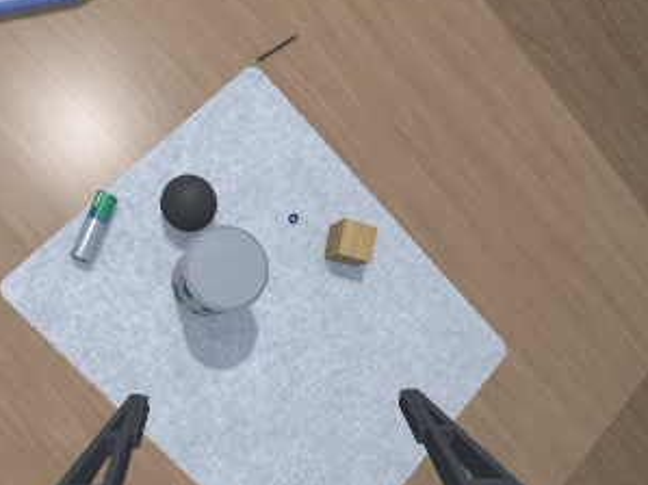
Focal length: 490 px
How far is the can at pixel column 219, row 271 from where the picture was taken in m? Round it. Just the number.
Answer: 0.4
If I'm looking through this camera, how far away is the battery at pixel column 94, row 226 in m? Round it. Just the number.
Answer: 0.45
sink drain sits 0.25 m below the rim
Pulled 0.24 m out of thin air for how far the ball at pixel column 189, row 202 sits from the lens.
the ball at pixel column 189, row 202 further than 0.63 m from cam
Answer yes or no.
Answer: No
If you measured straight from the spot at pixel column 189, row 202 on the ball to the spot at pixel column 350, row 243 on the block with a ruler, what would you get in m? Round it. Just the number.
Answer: 0.17
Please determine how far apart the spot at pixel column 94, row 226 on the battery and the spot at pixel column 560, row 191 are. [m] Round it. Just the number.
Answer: 0.58
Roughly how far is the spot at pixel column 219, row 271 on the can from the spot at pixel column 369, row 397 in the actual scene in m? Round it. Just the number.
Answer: 0.25
